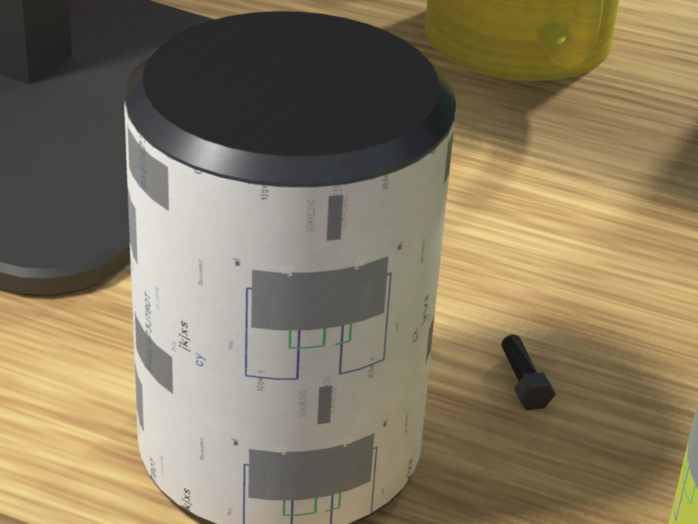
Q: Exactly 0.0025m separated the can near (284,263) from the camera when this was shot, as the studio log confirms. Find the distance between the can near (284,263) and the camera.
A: Roughly 0.327m. The 0.0025m figure must have the wrong number or unit.
